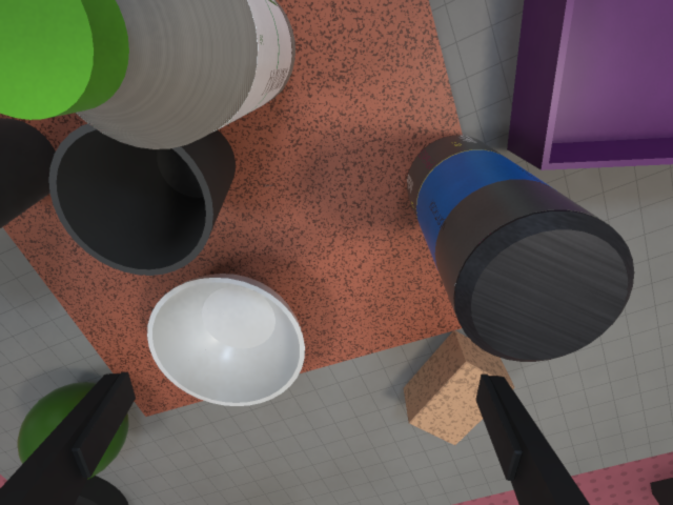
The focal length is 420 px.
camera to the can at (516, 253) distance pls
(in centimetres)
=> 11.9
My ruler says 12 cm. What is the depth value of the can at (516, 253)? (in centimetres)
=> 12
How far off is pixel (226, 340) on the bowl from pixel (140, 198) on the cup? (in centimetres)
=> 12
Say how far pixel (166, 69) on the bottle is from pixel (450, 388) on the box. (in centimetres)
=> 24.4
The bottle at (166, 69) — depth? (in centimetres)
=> 10
